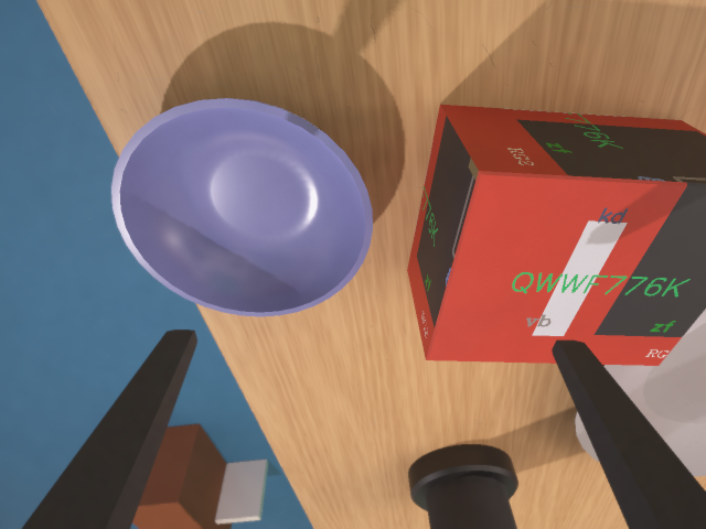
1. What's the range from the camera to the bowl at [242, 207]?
~195 millimeters
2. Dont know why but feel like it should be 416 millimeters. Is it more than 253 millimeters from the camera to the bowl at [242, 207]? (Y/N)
N
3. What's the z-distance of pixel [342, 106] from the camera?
~172 millimeters
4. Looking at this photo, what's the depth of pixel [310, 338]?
~258 millimeters
